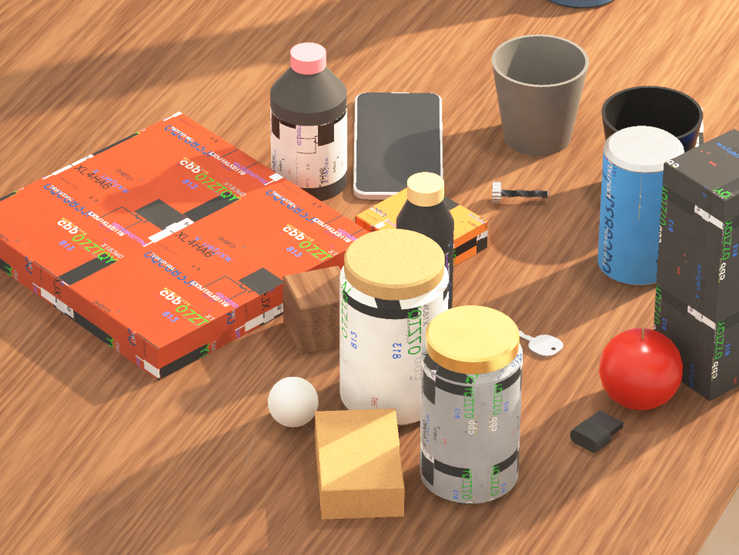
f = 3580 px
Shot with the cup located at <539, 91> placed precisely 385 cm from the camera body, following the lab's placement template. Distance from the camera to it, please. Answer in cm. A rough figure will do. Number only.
385
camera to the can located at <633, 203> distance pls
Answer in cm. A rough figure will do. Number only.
366
